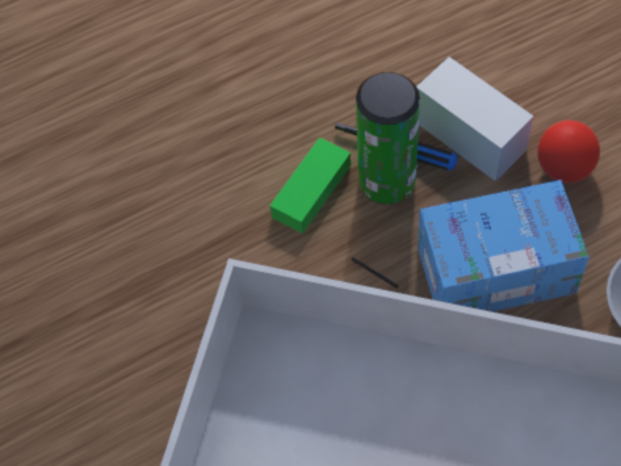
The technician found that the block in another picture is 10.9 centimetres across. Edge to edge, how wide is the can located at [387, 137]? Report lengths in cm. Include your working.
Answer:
Depth ≈ 96.8 cm
Edge pixels: (357, 138), (416, 138)
Apparent size = 416 - 357 = 59 px
Focal length ≈ 1150 px
True size = depth × apparent size / focal length = 96.8 × 59 / 1150 = 5.0 cm
